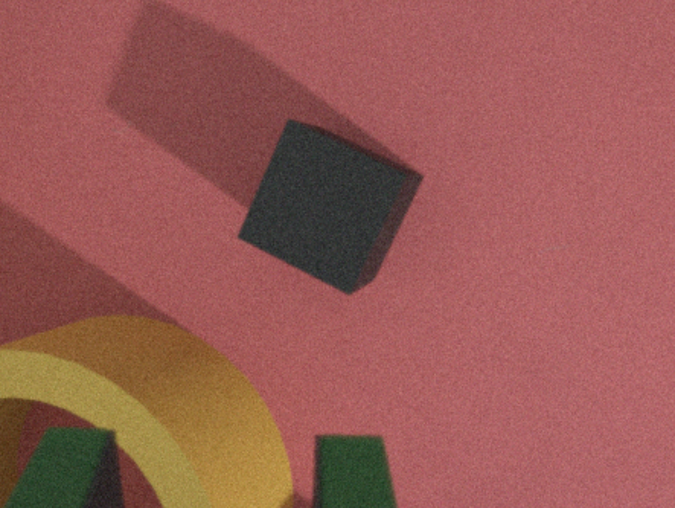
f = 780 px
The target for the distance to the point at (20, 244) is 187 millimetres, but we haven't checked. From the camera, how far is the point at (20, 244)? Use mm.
~222 millimetres
